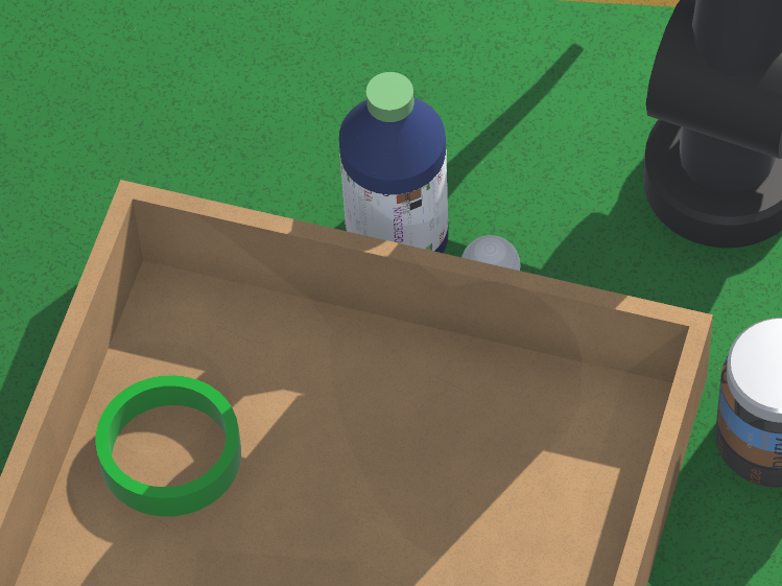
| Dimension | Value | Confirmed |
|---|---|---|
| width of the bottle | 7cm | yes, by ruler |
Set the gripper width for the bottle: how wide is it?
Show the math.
Real size ≈ 7.0 cm (as stated)
There's nothing to calculate: the width is 7.0 cm.
